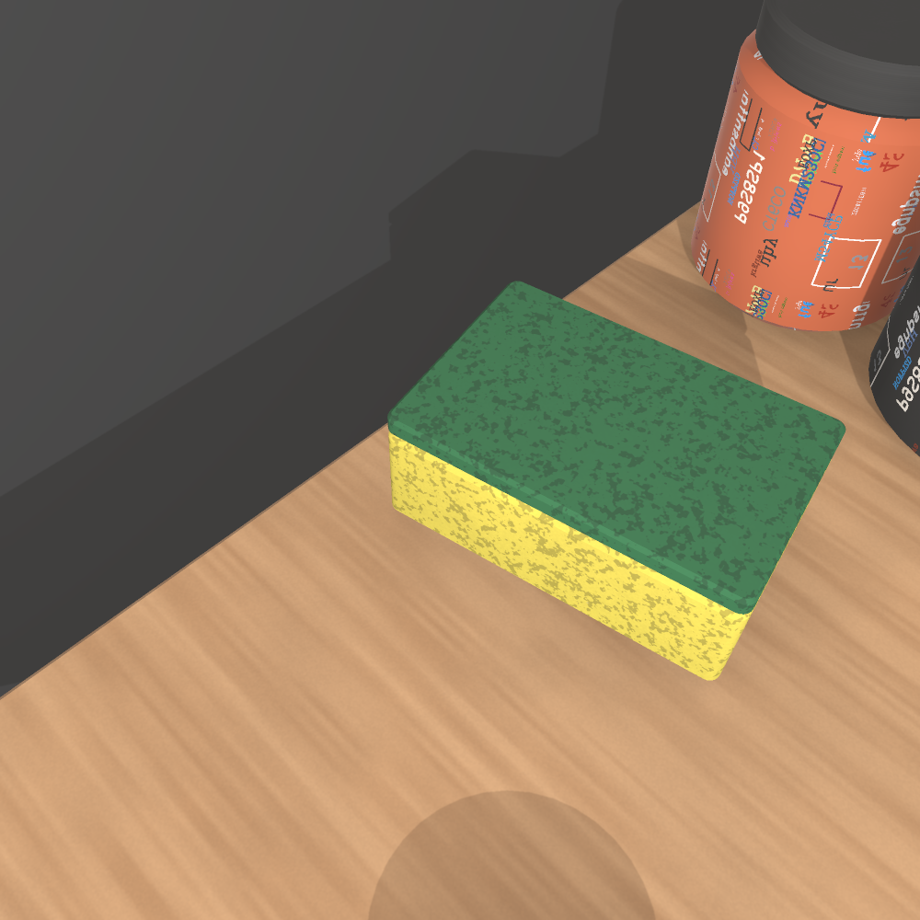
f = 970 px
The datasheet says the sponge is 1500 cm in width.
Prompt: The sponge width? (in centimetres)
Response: It looks closer to 9.9 cm, so I'd double-check that 1500 cm.

